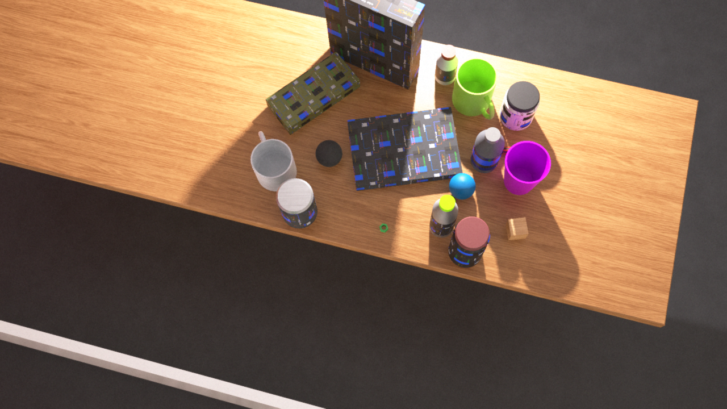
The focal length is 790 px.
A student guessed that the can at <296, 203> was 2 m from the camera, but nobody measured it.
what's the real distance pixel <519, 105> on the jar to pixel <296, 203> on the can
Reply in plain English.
Straight-line distance, pixel <519, 105> on the jar to pixel <296, 203> on the can: 0.5 m.
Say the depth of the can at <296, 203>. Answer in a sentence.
The depth of the can at <296, 203> is 1.6 m.
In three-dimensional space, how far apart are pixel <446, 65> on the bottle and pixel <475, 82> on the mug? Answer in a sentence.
The straight-line distance between pixel <446, 65> on the bottle and pixel <475, 82> on the mug is 0.1 m.
